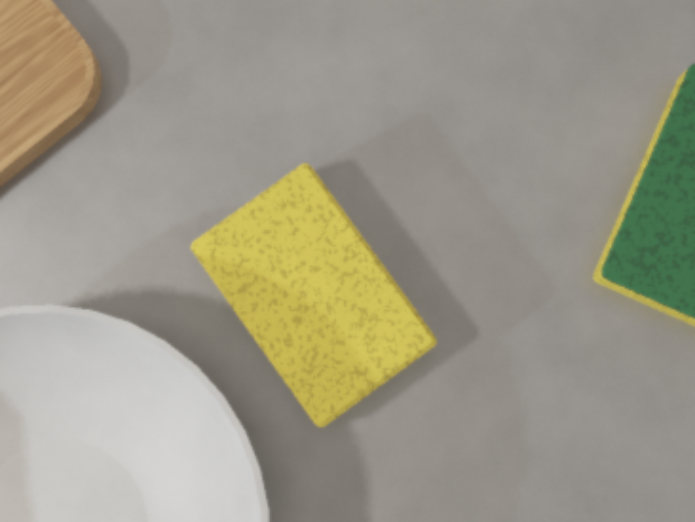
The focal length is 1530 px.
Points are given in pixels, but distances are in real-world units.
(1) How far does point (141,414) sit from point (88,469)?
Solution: 0.034 m.
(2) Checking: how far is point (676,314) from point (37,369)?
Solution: 0.274 m.
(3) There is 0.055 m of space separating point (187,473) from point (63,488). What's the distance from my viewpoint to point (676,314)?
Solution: 0.66 m.
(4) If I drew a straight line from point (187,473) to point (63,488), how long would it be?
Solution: 0.055 m.
